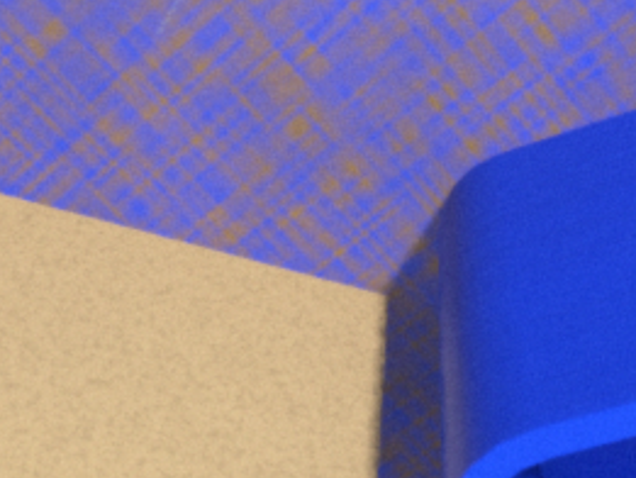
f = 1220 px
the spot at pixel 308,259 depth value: 21.5cm
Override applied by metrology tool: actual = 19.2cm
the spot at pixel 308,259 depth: 19.2cm
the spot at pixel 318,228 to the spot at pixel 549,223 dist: 4.5cm
